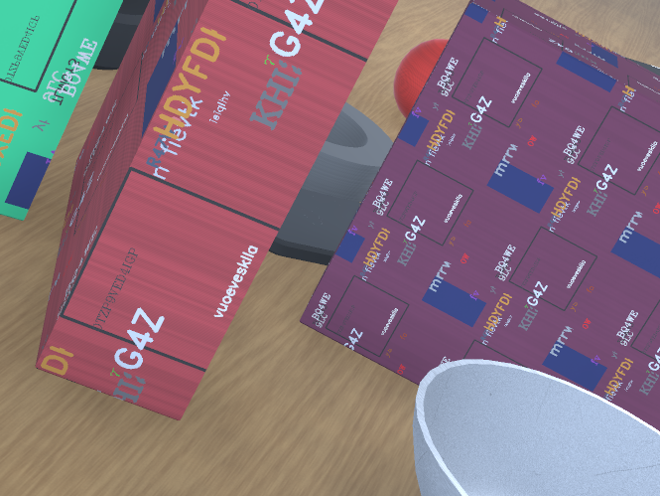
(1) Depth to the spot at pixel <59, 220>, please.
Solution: 0.65 metres
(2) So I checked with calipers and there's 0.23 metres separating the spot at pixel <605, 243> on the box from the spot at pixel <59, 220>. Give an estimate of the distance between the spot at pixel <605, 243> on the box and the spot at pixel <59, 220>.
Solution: 0.23 metres
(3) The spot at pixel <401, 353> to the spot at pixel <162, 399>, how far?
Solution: 0.15 metres
